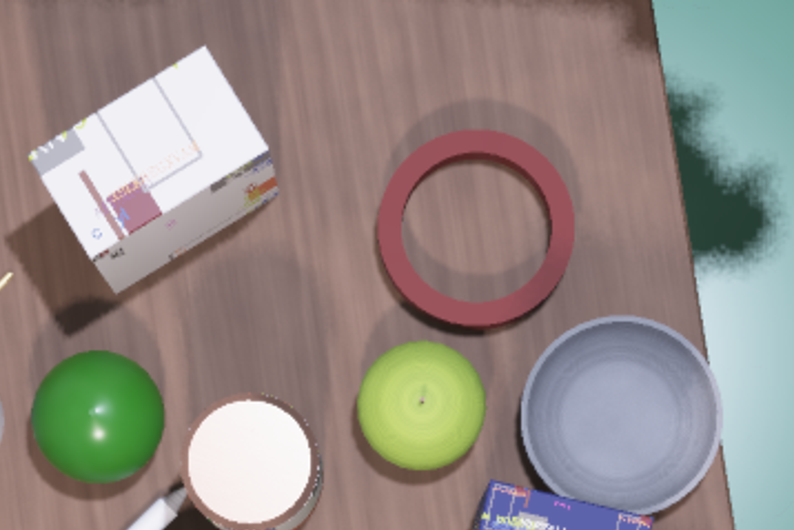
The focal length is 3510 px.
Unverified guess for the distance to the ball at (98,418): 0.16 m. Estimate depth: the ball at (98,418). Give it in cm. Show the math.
True span ≈ 6.4 cm
Endpoints: (32, 416), (163, 416)
Span in the image = 163 - 32 = 131 px
Depth = focal length · true span / span in the image = 3510 · 6.4 / 131 = 171.5 cm
